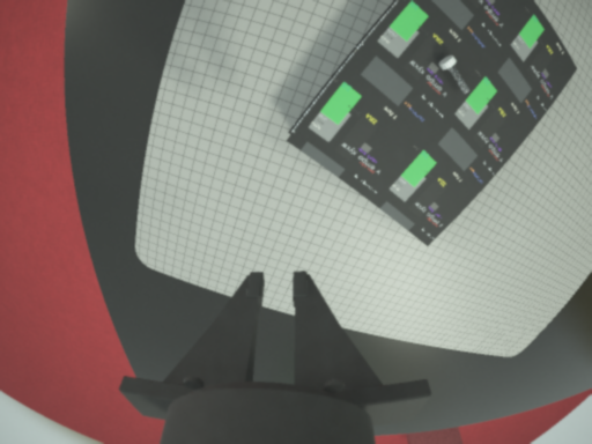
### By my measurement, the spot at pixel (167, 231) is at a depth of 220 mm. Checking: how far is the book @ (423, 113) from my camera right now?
152 mm

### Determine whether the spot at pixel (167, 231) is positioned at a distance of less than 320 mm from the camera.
yes

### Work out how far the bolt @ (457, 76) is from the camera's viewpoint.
134 mm

